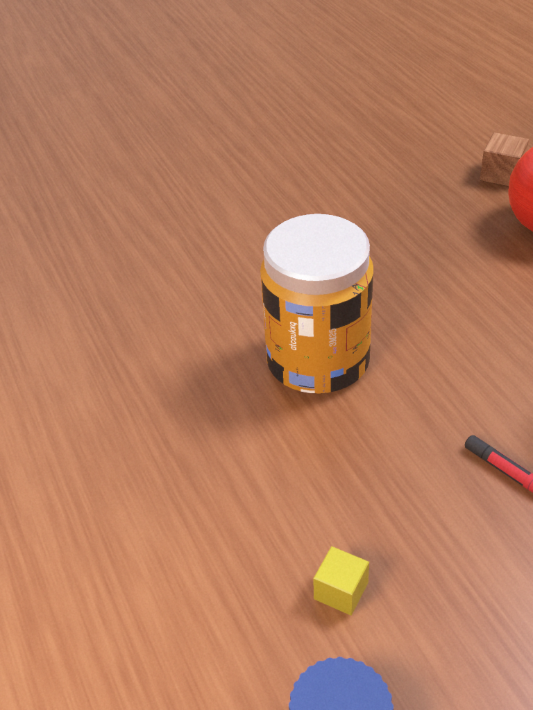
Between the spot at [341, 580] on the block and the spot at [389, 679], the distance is 5.5 cm.
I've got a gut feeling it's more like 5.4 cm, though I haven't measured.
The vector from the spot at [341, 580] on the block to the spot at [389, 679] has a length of 5.5 cm.
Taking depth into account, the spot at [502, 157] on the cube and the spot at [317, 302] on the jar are 29.4 cm apart.
